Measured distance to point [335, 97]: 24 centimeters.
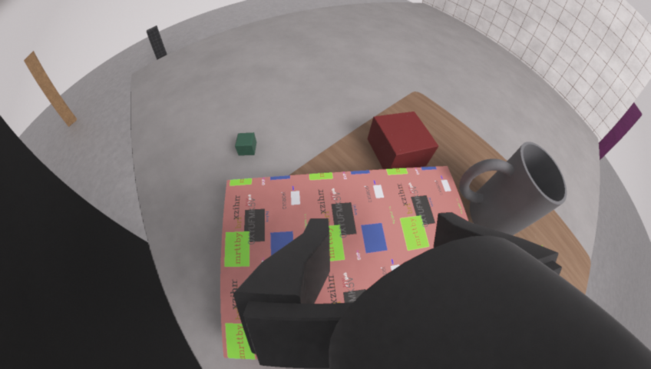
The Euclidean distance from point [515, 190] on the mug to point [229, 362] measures 22 centimeters.
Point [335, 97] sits 24 centimeters from the camera.
